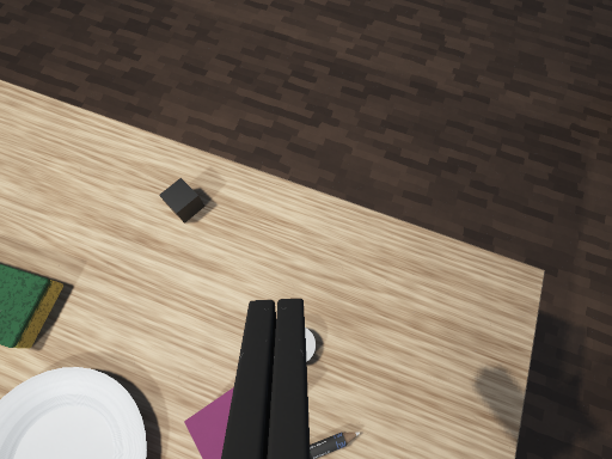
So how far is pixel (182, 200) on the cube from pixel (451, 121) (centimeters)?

123

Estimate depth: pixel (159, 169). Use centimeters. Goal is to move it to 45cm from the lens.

44

